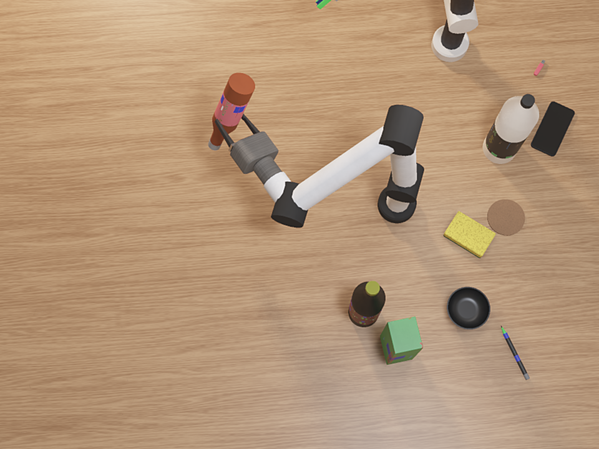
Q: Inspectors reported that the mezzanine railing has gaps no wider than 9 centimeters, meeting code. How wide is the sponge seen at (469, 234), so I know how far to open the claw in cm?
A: 8 centimeters
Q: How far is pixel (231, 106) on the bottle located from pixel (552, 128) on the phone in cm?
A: 89 centimeters
